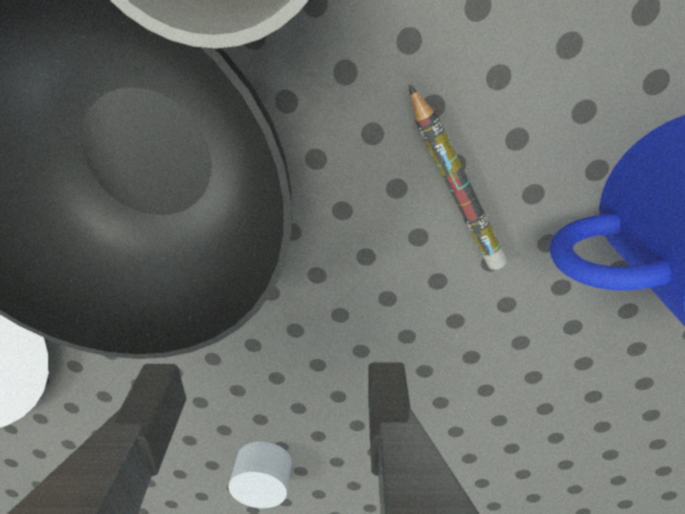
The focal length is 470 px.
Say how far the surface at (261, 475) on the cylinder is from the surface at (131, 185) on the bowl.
21.8 cm.
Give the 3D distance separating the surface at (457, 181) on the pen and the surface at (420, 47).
6.4 cm.
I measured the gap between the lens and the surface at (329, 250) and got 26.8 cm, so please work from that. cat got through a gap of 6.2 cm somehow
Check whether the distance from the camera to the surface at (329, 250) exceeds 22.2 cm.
Yes.
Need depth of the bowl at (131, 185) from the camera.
25 cm.
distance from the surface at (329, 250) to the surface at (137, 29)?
14 cm.
